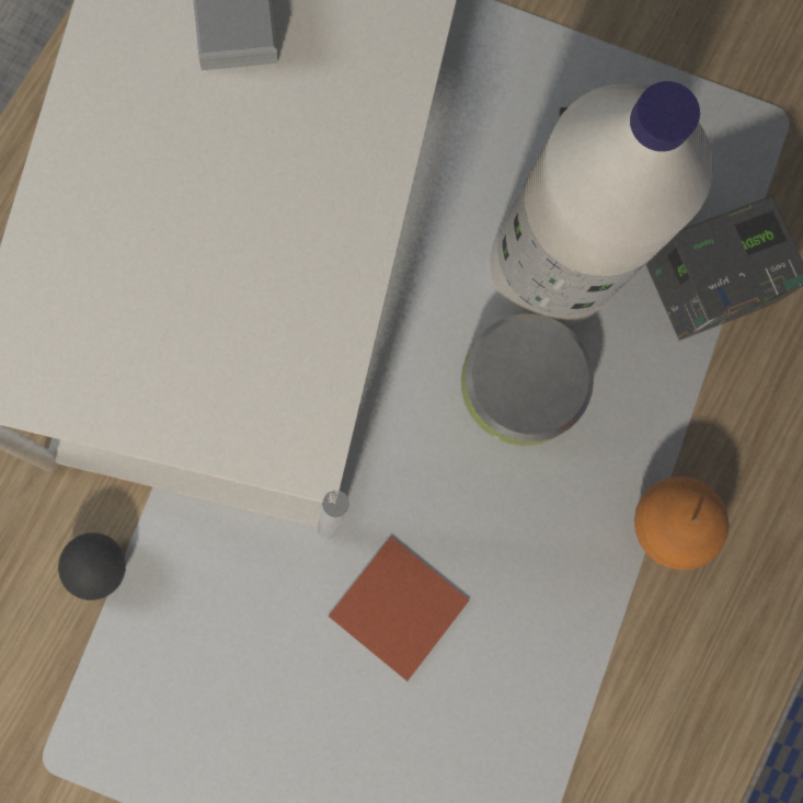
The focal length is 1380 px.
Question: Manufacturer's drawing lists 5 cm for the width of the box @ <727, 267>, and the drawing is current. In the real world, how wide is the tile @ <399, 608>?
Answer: ~4.9 cm

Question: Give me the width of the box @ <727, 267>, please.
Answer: 5 cm

